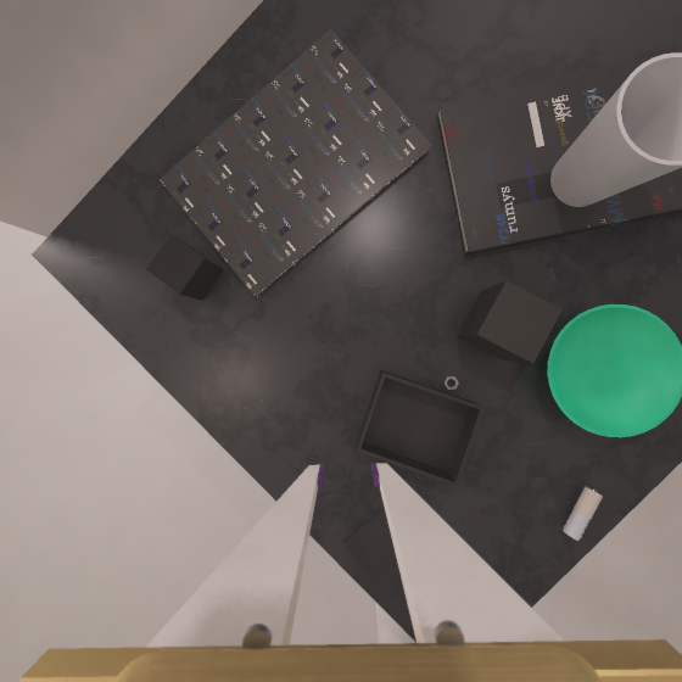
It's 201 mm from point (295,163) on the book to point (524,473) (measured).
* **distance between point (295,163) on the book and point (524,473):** 201 mm.
